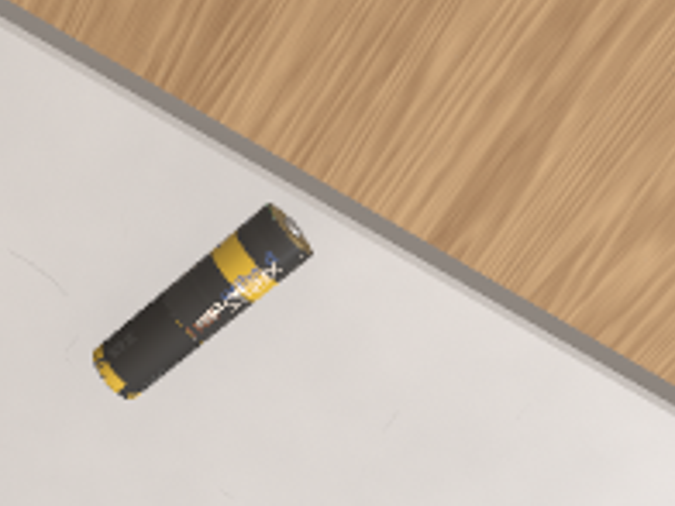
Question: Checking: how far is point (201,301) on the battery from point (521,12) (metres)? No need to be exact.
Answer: Approx. 0.68 meters.

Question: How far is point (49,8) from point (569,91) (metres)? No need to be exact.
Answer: Approx. 0.42 meters.

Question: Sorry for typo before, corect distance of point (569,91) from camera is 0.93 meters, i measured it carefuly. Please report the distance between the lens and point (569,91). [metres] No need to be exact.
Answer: 0.93 meters.

